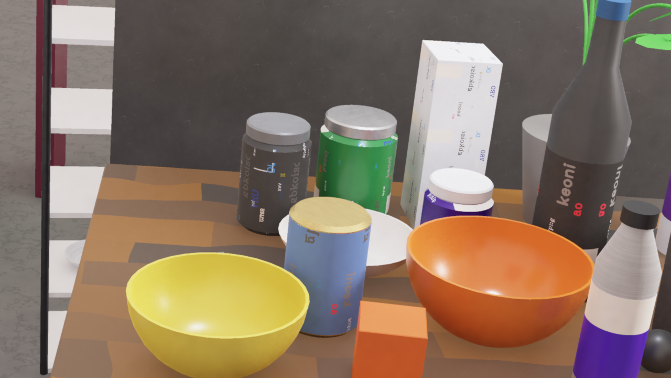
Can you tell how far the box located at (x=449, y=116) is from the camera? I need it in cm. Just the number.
124
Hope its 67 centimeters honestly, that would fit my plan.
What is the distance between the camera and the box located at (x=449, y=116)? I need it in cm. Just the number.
124
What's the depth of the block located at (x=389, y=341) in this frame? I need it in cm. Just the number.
95
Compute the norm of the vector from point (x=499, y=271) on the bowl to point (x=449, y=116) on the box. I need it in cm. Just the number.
19
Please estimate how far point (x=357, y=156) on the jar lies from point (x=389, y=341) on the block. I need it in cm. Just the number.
33
